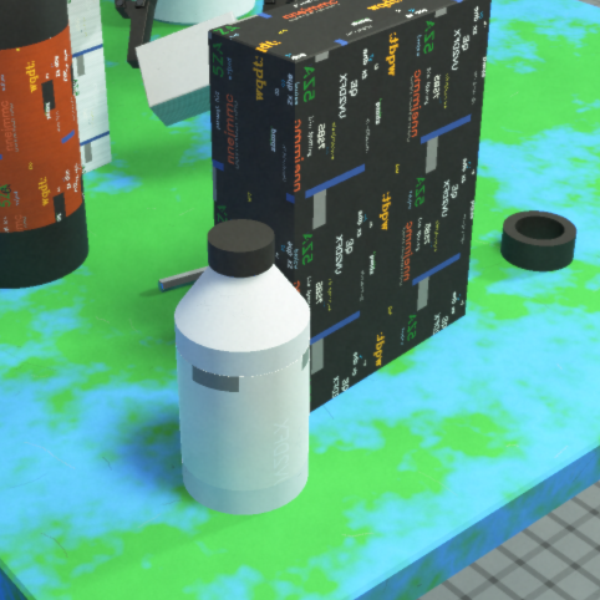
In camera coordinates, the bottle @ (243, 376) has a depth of 22 inches.
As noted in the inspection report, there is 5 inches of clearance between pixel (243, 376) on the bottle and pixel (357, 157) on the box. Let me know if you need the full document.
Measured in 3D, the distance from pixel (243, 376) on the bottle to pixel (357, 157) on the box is 5 inches.
